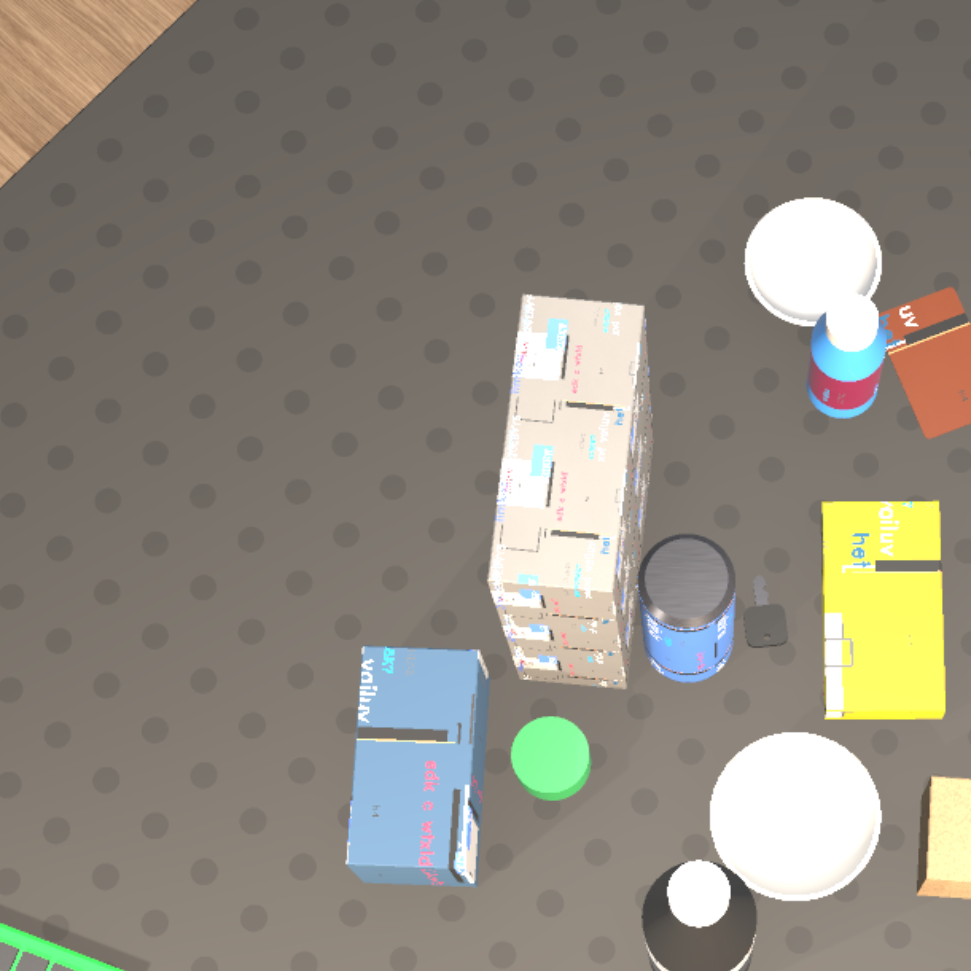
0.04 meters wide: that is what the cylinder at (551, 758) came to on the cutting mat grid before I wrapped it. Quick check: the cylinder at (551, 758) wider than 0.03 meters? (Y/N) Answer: Y
